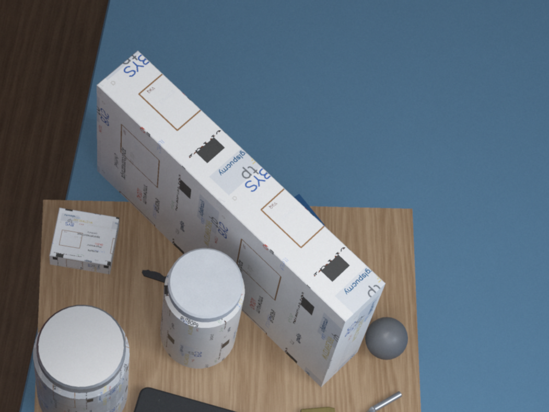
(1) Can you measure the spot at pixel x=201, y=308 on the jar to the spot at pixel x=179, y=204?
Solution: I'd say 0.13 m.
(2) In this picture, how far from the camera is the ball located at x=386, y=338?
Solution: It's roughly 1.82 m from the lens.
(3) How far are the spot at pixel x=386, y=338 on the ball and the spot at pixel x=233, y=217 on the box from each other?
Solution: Just about 0.23 m.
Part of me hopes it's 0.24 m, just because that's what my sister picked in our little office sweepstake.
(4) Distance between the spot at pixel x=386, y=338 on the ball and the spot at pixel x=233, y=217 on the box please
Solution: ~0.23 m
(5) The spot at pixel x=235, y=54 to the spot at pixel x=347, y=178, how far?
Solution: 0.18 m or so.
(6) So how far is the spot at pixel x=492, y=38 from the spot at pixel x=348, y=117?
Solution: My estimate is 0.19 m.
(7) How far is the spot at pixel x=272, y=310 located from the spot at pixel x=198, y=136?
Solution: Roughly 0.19 m in a straight line.
